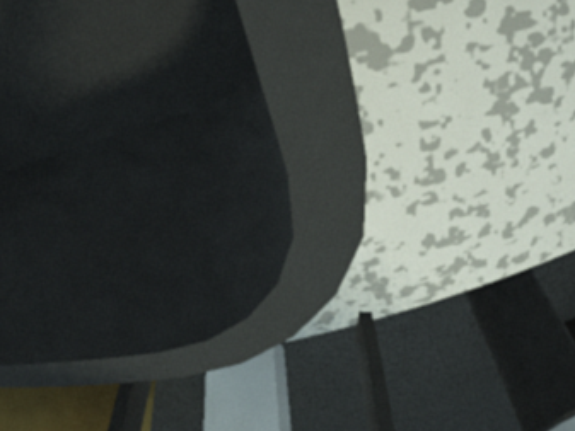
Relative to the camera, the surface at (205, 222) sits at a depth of 7.4 centimeters.
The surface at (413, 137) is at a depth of 13.1 centimeters.
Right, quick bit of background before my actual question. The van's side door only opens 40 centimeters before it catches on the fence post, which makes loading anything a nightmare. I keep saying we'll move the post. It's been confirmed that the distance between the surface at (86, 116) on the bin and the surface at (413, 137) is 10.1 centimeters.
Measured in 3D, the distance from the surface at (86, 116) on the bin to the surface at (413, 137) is 10.1 centimeters.
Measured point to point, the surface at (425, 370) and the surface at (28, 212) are 201.3 centimeters apart.
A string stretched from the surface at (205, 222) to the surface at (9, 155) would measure 9 centimeters.
